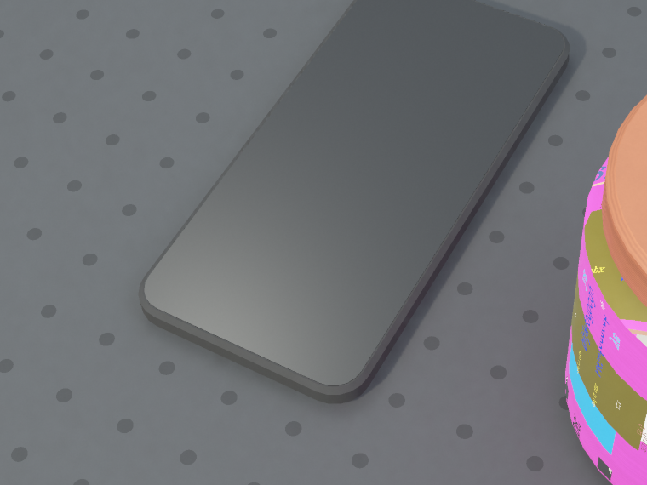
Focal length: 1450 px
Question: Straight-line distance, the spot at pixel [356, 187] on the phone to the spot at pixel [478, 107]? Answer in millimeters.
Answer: about 49 millimeters

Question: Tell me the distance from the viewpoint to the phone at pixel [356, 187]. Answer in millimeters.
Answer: about 441 millimeters

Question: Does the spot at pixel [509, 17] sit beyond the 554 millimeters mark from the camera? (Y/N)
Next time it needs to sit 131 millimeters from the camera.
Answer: N

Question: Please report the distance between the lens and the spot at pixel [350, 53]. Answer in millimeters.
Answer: about 474 millimeters

